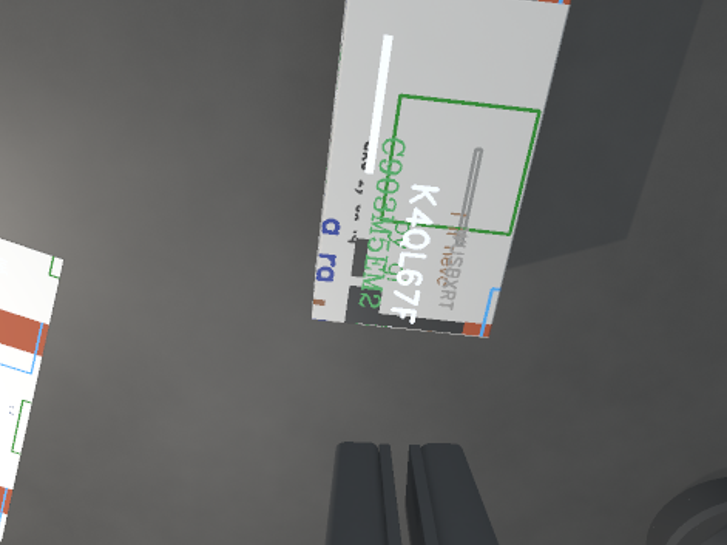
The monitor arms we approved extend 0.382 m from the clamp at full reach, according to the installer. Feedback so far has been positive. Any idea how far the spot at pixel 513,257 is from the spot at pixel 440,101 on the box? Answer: 0.117 m
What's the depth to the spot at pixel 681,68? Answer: 0.278 m
